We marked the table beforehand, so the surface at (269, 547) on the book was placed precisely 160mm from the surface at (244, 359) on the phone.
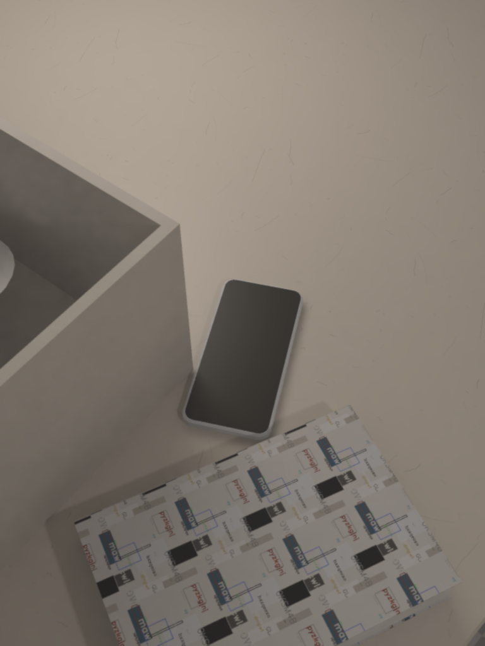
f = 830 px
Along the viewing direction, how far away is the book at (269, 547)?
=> 526mm
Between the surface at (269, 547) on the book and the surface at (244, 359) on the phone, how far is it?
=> 160mm
